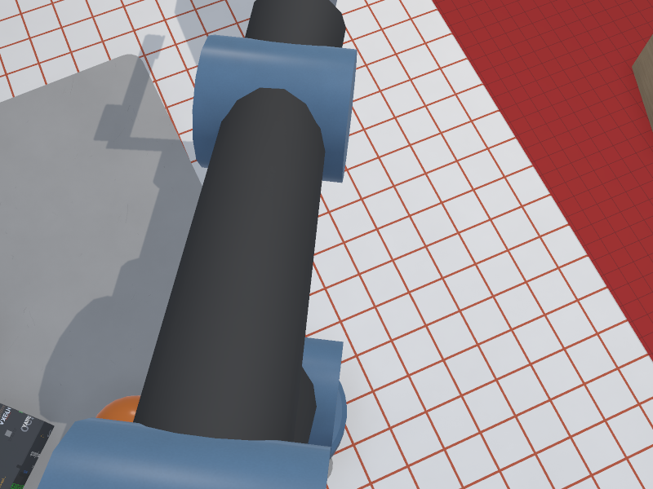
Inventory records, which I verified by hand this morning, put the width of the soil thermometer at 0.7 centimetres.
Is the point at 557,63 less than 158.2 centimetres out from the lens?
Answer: Nope
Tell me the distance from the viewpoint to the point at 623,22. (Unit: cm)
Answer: Approximately 193.6 centimetres
